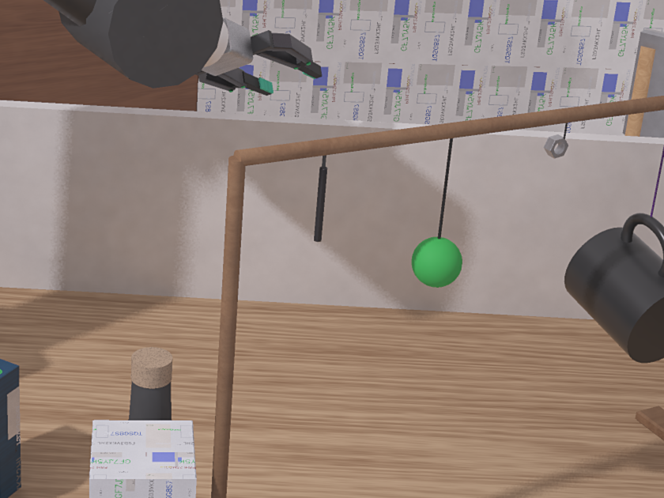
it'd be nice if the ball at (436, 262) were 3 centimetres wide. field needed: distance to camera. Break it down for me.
Actual size ~ 3.9 cm
Opposite edges: (414, 273), (459, 250)
Size in the image = sqrt((459 - 414)**2 + (273 - 250)**2) = 51 px
Focal length ~ 1310 px
Distance from the camera = focal length * actual size / size in the image = 1310 * 3.9 / 51 = 100.2 cm
